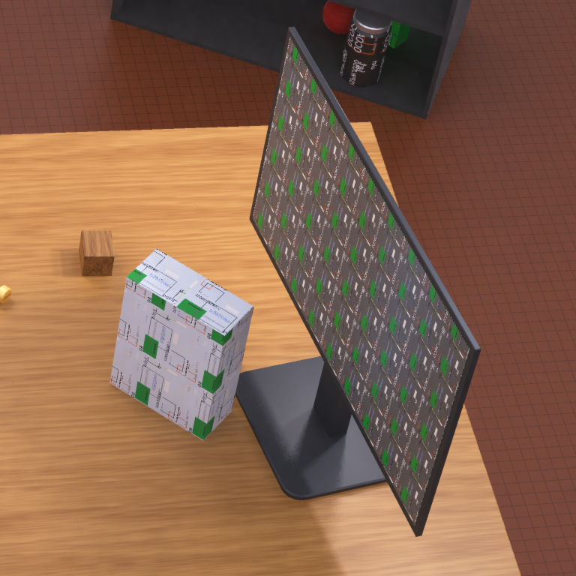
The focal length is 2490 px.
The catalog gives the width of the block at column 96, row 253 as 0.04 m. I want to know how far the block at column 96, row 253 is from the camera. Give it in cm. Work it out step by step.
Real size ≈ 4.0 cm (as stated)
Endpoints: (79, 253), (113, 253)
Size in the image = 113 - 79 = 34 px
Depth = focal length × real size / size in the image = 2490 × 4.0 / 34 = 292.9 cm
